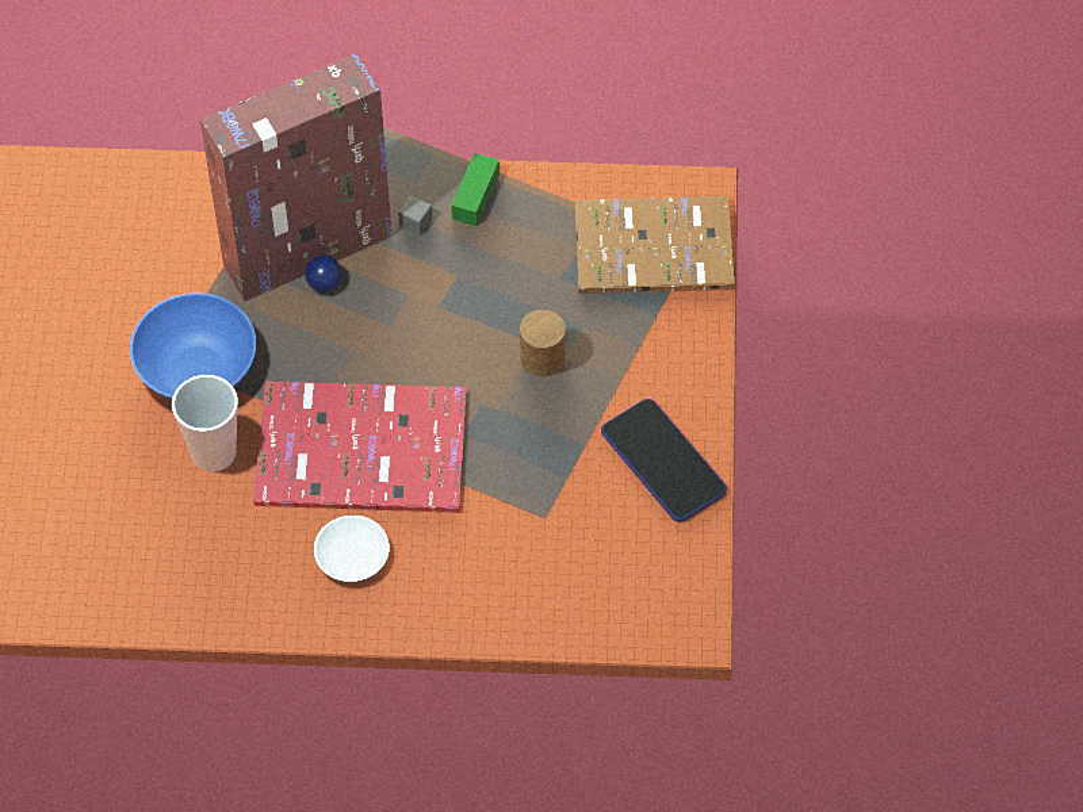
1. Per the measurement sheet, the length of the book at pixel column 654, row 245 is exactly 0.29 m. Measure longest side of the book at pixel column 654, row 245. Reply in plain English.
It's 0.29 m long.
